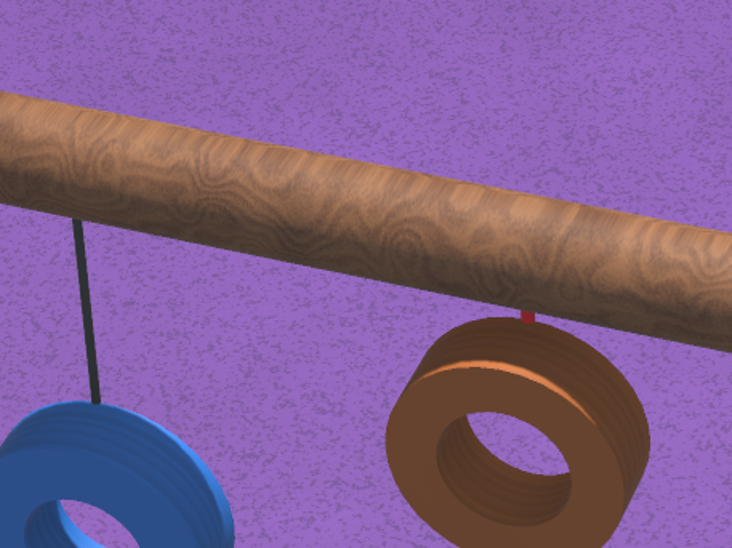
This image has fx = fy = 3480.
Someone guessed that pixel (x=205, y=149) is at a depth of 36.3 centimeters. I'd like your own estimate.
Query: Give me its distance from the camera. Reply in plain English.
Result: About 77.3 centimeters.
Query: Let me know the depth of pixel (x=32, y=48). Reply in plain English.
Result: I'd say 115.7 centimeters.
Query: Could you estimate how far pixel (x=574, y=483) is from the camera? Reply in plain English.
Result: 76.7 centimeters from the camera.
